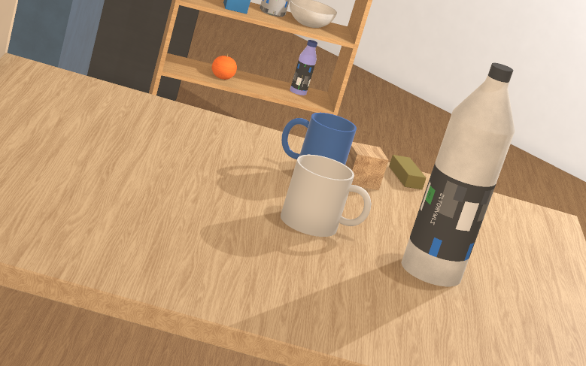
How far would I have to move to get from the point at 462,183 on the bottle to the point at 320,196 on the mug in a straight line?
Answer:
0.7 ft
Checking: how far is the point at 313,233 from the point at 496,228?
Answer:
1.2 ft
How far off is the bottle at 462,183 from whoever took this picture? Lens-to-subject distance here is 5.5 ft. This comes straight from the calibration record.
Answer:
5.5 ft
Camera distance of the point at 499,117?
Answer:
5.4 ft
